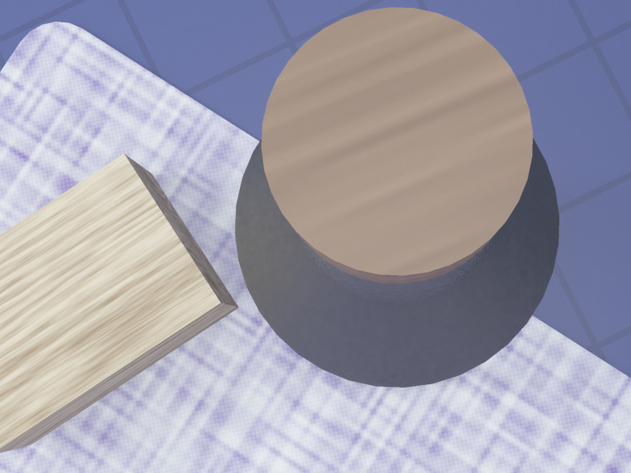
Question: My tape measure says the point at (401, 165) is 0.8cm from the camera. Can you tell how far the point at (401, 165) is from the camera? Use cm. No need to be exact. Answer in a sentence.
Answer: I think there's been a mix-up: it looks like 14cm, not 0.8cm.

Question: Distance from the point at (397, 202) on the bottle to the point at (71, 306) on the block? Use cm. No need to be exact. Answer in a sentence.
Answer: They're about 21cm apart.

